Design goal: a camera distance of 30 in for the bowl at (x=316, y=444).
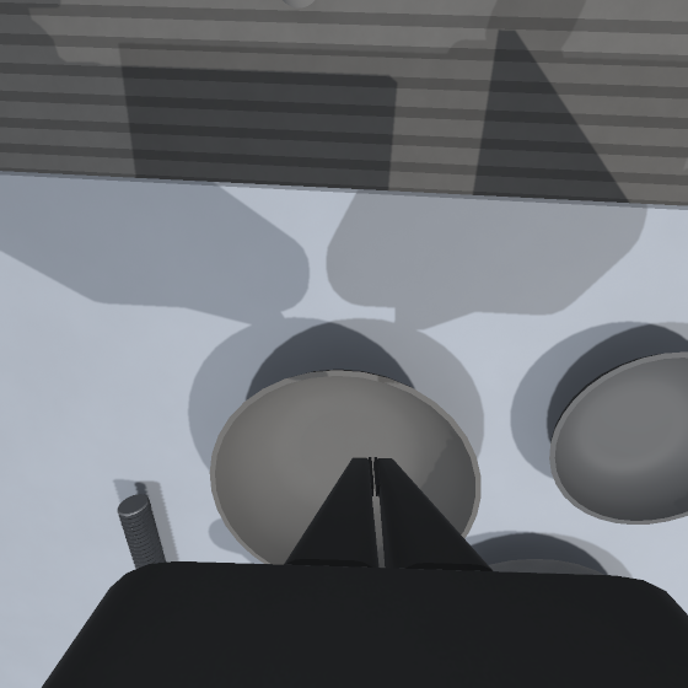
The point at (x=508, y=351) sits 8.7 in from the camera.
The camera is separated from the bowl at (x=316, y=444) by 9.7 in.
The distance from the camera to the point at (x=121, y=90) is 30.4 in.
